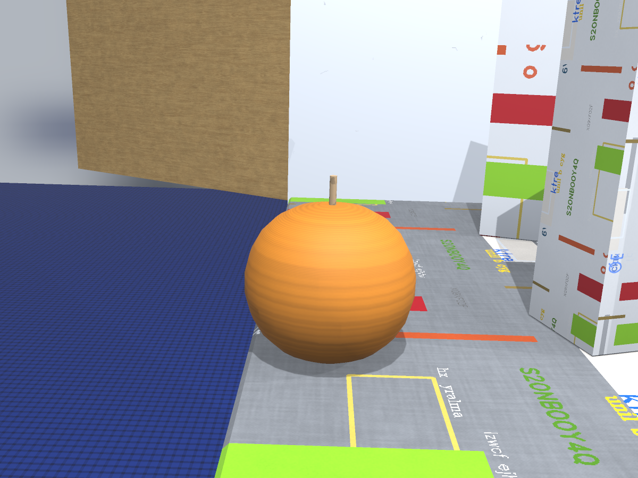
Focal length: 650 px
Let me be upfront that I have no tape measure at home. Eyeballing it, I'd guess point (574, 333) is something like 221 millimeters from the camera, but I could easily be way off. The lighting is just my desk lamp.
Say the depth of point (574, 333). Looks like 253 millimeters.
